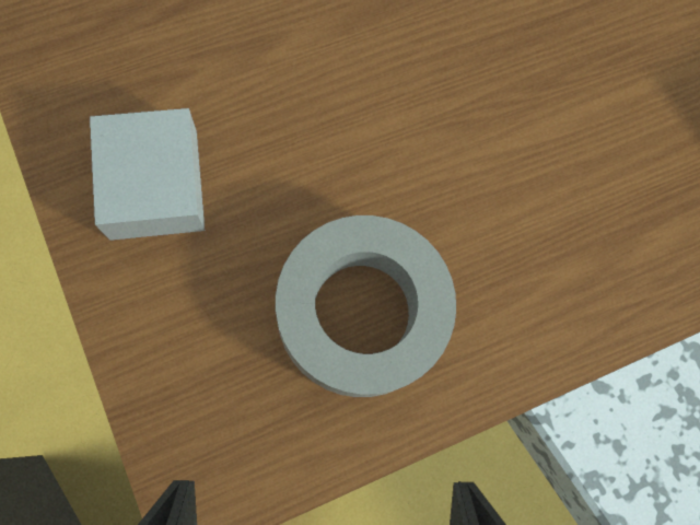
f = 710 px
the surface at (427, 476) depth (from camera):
86.4 centimetres
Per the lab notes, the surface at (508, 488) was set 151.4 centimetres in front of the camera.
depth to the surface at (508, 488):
151.4 centimetres
